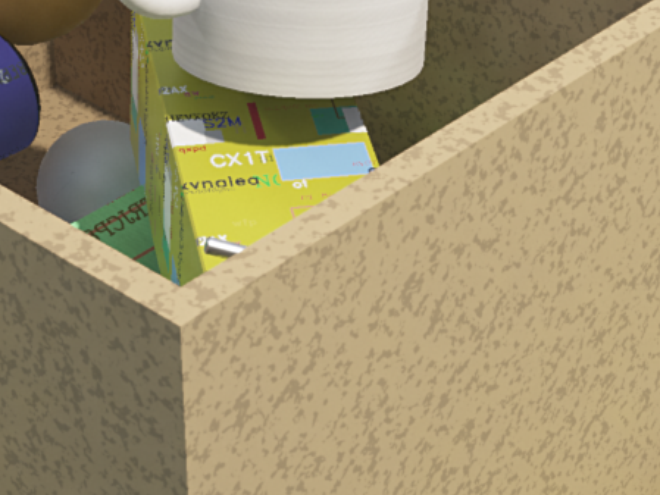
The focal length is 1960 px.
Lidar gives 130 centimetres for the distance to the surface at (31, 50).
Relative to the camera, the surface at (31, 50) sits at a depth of 130 centimetres.
